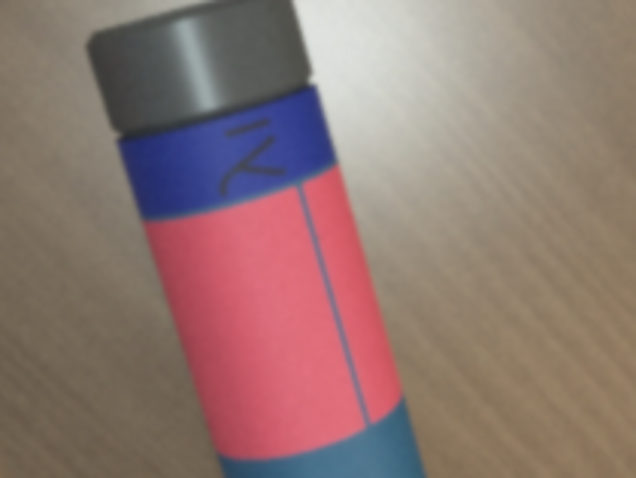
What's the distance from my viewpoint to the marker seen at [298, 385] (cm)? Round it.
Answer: 11 cm
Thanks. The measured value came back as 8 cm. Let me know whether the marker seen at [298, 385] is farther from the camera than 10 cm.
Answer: nope
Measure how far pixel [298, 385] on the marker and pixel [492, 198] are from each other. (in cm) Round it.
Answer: 2 cm
